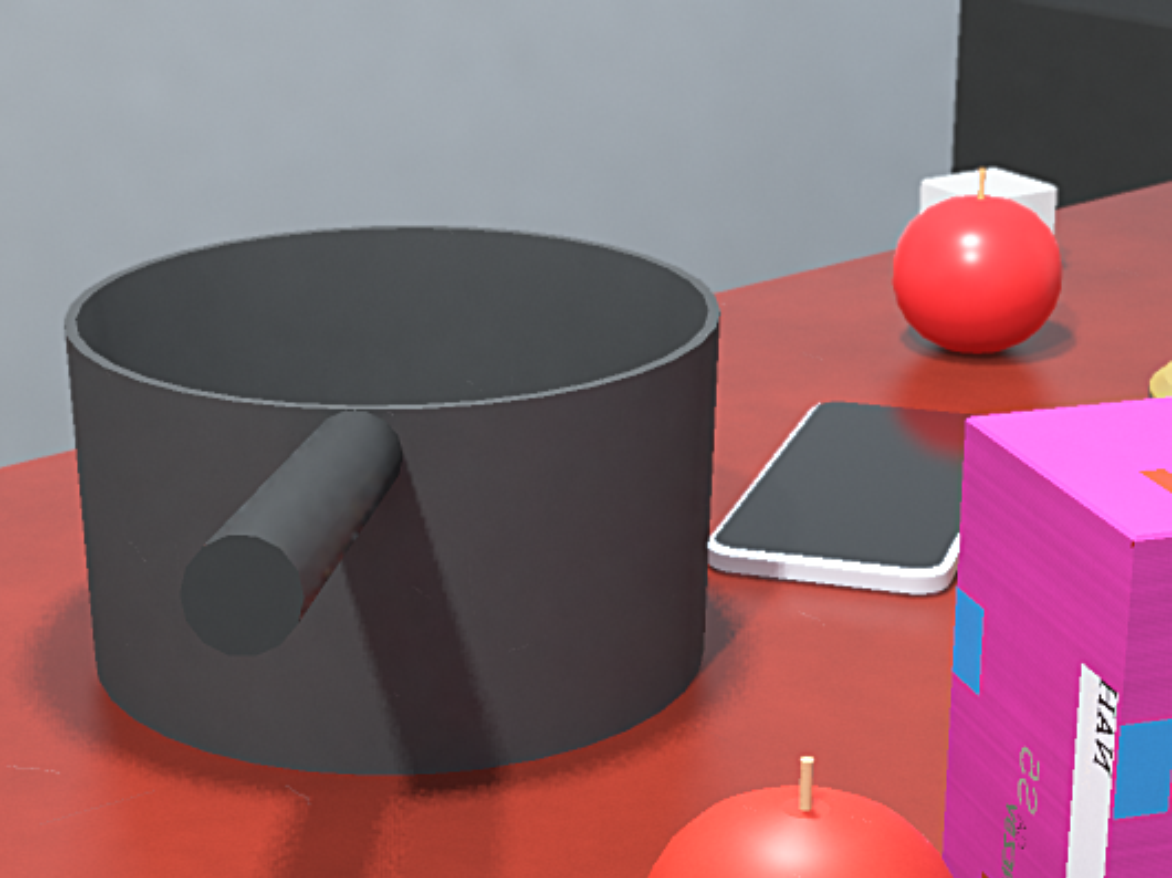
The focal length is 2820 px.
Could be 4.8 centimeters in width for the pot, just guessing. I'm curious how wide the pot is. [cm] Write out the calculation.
Depth: about 72.2 cm
Opposite edges: (80, 500), (710, 500)
Apparent size = 710 - 80 = 630 px
Actual size = depth * apparent size / focal length = 72.2 * 630 / 2820 = 16.1 cm
